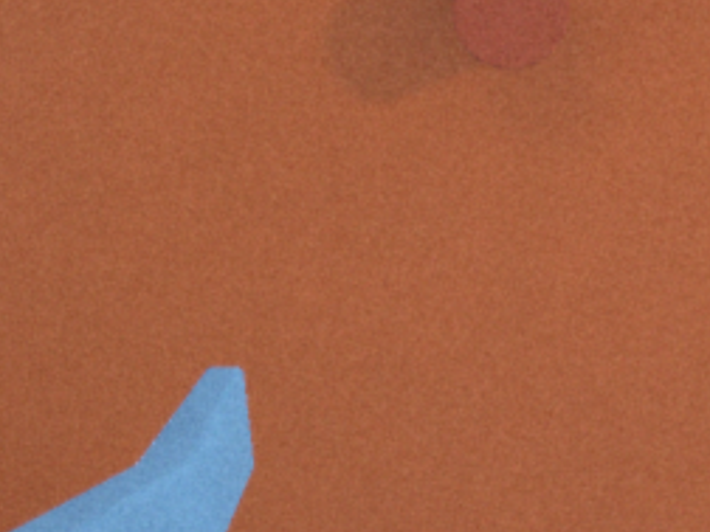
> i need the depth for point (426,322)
About 0.478 meters.
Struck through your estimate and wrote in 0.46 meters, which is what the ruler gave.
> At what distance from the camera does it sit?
The camera is 0.46 meters from point (426,322).
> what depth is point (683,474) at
The depth is 0.476 meters.
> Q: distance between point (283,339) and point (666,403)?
I get 0.155 meters.
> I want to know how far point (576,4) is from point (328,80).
I get 0.092 meters.
